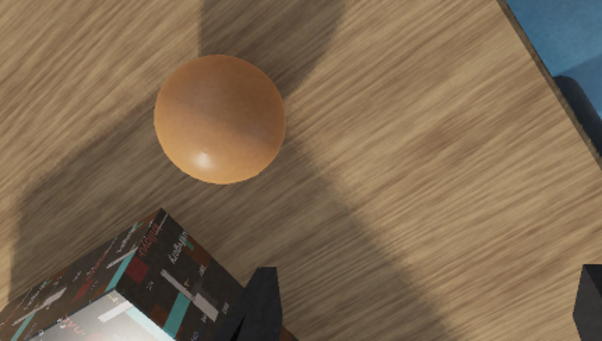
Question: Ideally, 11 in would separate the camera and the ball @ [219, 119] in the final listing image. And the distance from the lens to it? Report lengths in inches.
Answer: Approx. 8 in

